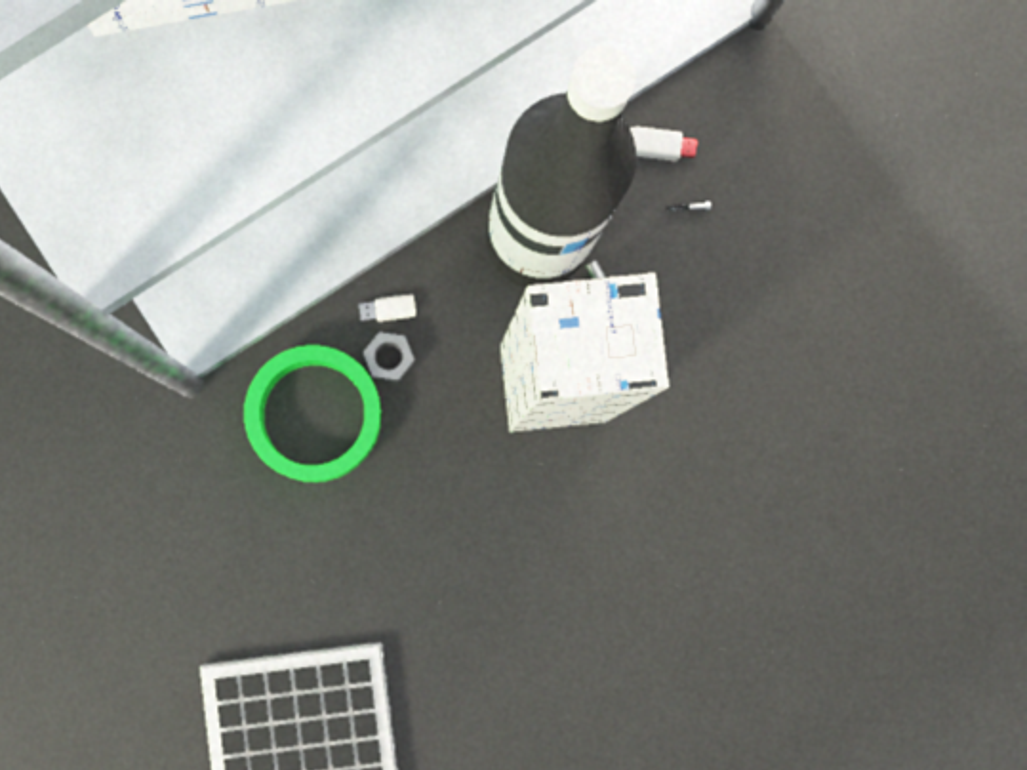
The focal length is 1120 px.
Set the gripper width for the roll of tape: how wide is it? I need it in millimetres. About 94 millimetres.
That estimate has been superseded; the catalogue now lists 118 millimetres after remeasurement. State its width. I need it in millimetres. 118 millimetres.
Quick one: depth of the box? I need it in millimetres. About 775 millimetres.
